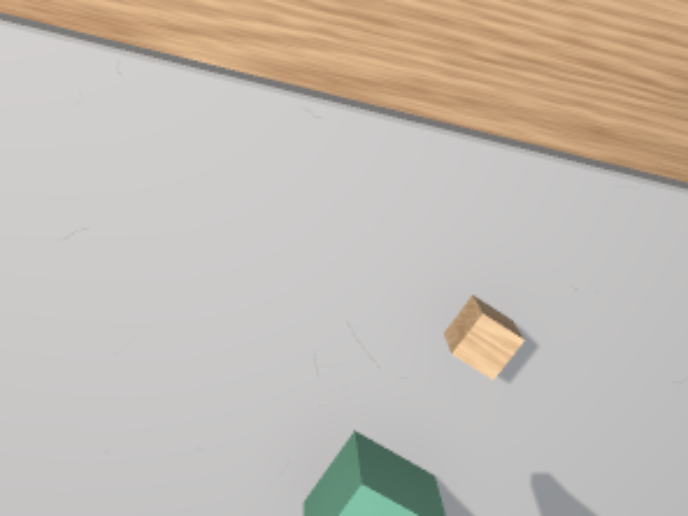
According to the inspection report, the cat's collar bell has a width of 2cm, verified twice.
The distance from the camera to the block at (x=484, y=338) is 44cm.
